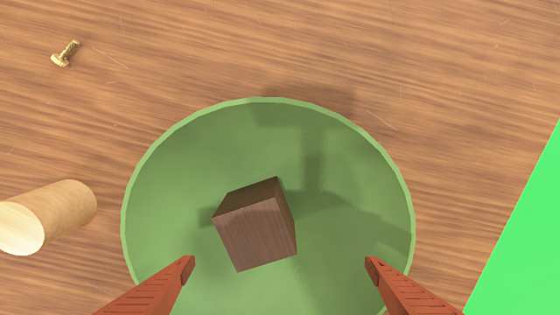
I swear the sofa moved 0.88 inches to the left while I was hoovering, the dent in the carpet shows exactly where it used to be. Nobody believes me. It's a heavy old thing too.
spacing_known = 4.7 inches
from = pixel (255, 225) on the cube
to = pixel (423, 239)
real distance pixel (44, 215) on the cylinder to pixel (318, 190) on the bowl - 5.9 inches.
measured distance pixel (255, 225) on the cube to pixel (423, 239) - 4.7 inches.
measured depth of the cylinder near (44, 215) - 4.7 inches.
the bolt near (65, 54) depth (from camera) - 5 inches.
